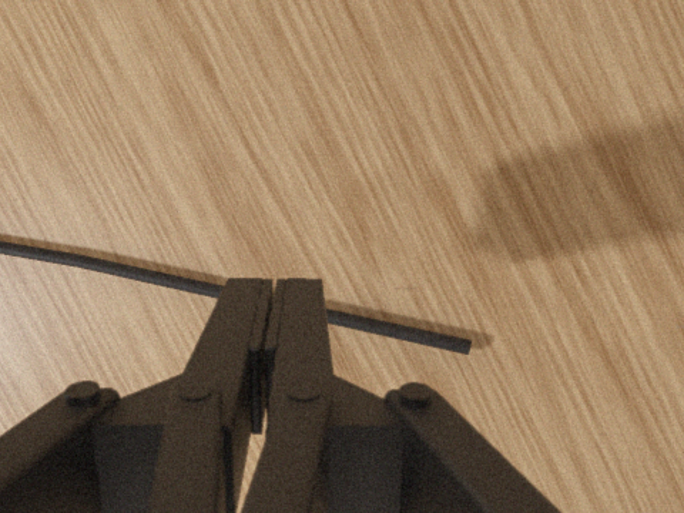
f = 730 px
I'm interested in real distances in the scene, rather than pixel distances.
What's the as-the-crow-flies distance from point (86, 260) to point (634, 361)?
around 13.4 cm
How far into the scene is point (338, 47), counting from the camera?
around 15.9 cm
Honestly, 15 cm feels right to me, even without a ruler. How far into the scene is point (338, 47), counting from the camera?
around 15.9 cm
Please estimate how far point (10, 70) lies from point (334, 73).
around 8.6 cm
